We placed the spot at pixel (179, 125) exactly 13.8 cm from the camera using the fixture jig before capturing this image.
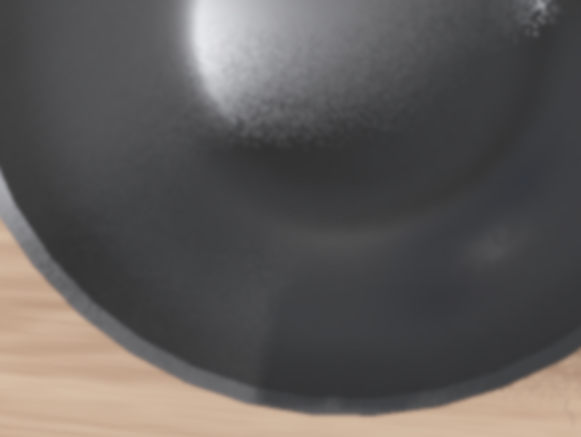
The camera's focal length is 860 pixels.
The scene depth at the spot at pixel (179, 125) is 13.8 cm.
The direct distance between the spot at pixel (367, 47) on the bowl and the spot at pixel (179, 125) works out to 3.2 cm.
